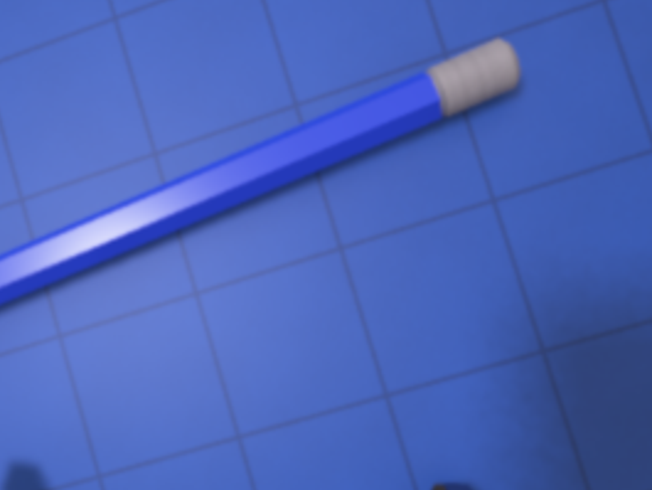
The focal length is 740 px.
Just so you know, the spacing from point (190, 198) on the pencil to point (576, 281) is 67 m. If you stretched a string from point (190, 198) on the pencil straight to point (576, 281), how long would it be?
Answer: About 67 mm, going by the photo. Is 67 m a typo?
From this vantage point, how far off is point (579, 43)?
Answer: ~139 mm
